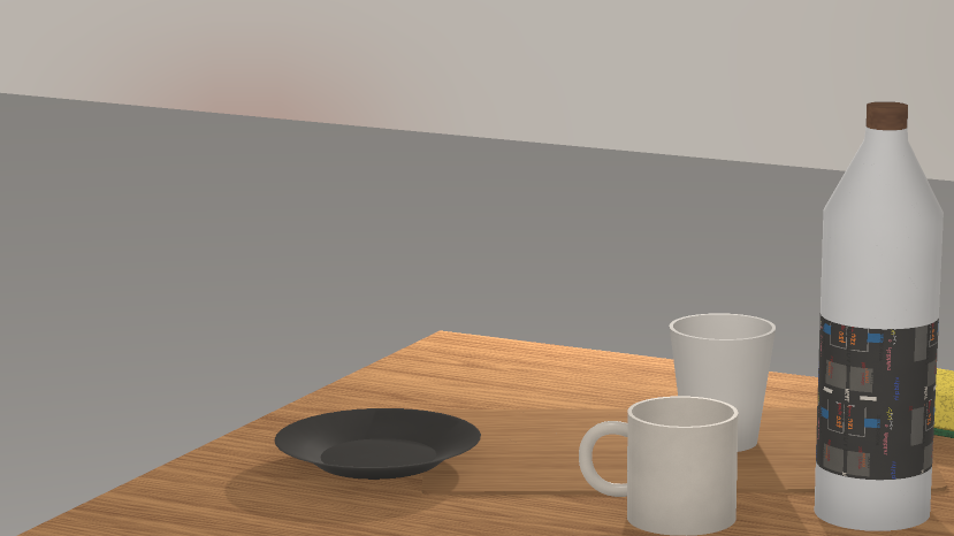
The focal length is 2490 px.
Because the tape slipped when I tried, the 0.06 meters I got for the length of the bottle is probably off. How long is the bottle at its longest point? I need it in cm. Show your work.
Distance ~ 182.0 cm
Edge pixels: (873, 530), (886, 102)
Span in pixels = sqrt((886 - 873)**2 + (530 - 102)**2) = 428 px
Real span = distance * span in pixels / focal length = 182.0 * 428 / 2490 = 31.3 cm
